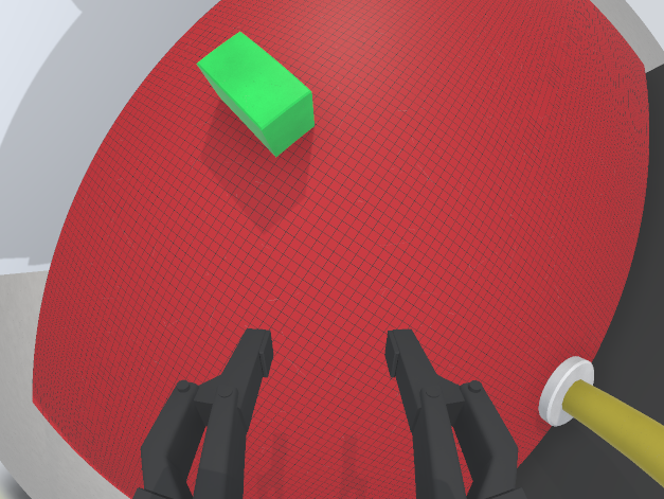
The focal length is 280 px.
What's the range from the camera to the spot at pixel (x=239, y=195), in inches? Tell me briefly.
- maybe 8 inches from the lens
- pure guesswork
The depth is 8.5 inches.
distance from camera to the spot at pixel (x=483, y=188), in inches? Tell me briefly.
Estimated at 8.8 inches.
